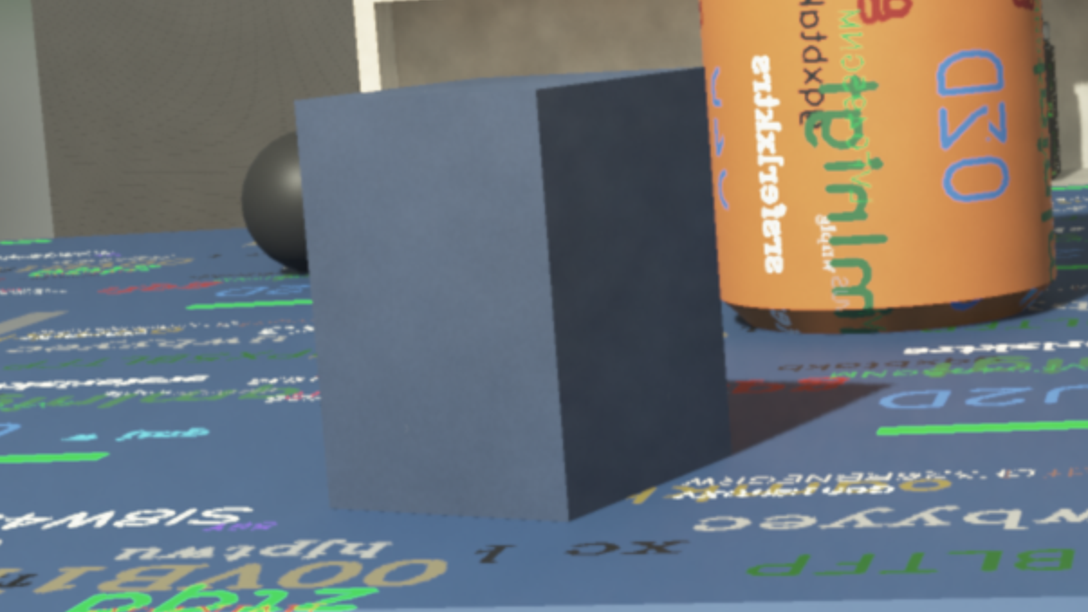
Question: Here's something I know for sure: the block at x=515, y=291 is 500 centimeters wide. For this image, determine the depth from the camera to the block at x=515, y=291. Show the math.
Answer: 500 centimeters can't be right, so I'll go by the picture.
True size ≈ 6.2 cm
Edge pixels: (312, 314), (719, 286)
Apparent size = √((719 − 312)² + (314 − 286)²) = 408 px
Focal length ≈ 2540 px
Depth = focal length × true size / apparent size = 2540 × 6.2 / 408 = 38.6 cm
